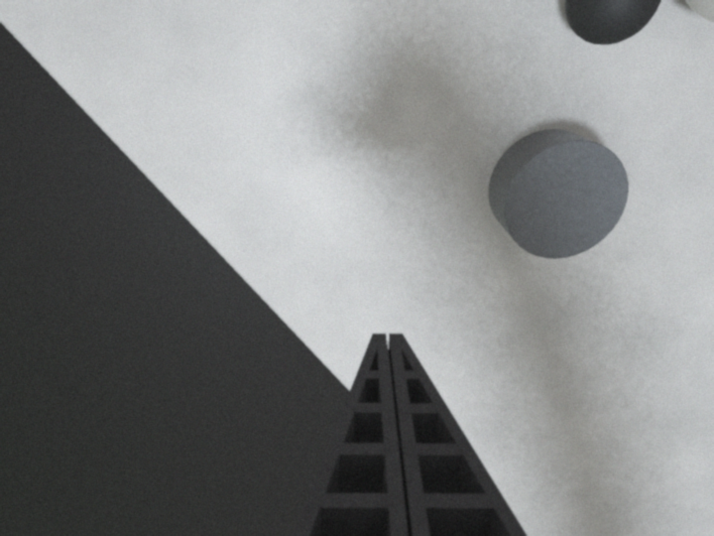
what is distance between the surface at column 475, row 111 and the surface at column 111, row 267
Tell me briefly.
Estimated: 1137 mm.
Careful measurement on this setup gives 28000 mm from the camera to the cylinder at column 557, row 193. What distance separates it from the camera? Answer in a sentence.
About 246 mm, going by the photo. Is 28000 mm a typo?
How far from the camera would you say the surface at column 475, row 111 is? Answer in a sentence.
The surface at column 475, row 111 sits about 258 mm away.
